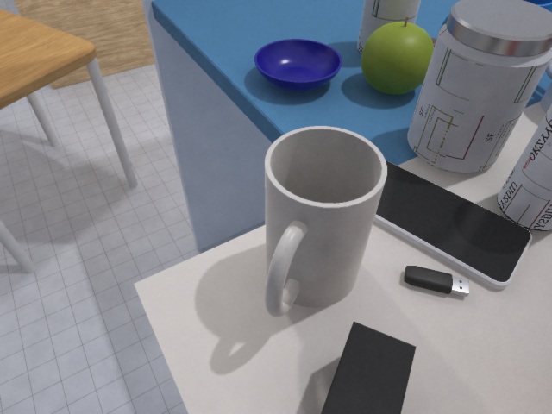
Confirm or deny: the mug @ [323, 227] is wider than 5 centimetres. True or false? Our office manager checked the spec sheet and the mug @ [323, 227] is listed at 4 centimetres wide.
False
